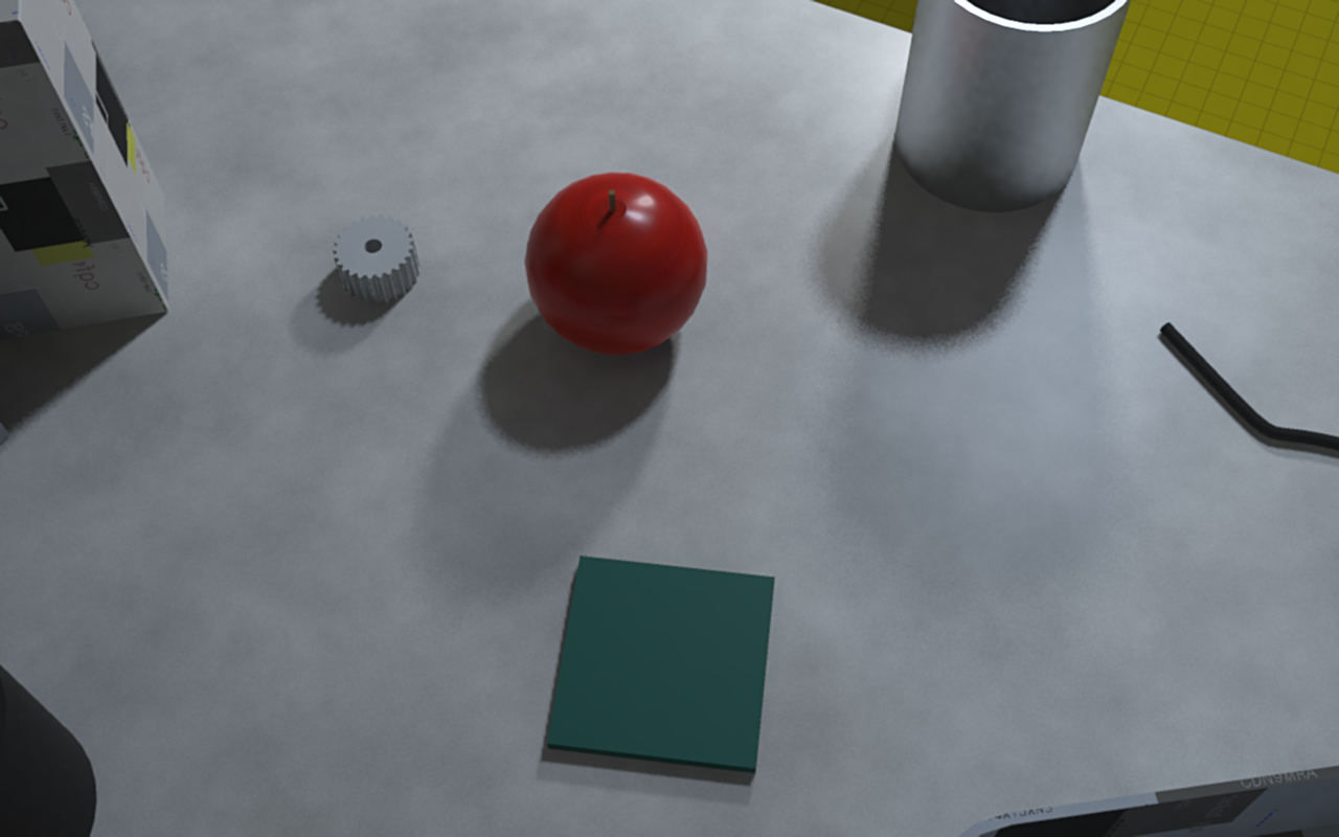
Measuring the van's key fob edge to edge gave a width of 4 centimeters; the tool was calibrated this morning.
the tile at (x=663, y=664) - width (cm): 7
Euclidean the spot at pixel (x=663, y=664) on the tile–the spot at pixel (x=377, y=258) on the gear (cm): 22
